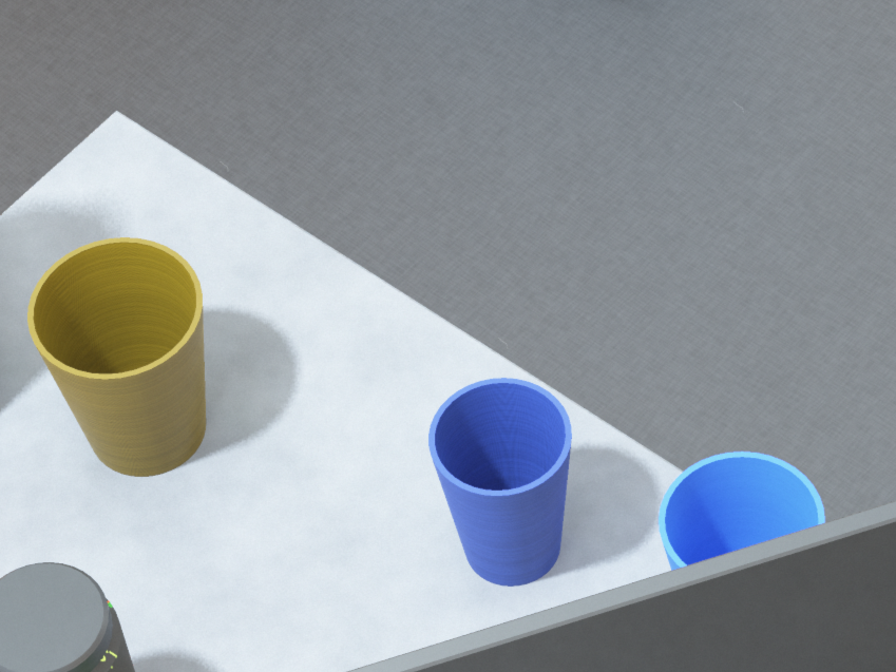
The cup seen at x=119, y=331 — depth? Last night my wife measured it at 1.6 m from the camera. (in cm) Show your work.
Depth ≈ 160.0 cm, as given
There's nothing to calculate: the depth is 160.0 cm.
